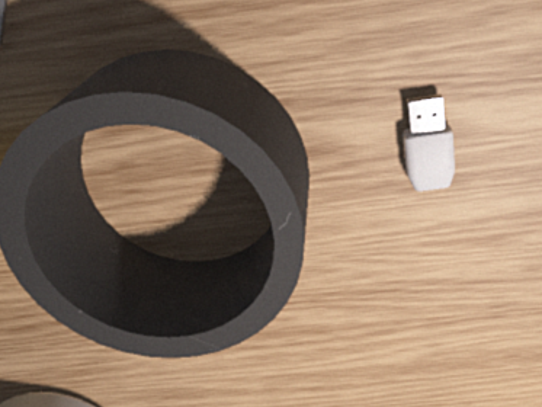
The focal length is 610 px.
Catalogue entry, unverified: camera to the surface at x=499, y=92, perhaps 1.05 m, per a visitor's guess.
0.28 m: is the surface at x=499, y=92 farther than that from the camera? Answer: No.
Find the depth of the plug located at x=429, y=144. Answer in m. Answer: 0.21
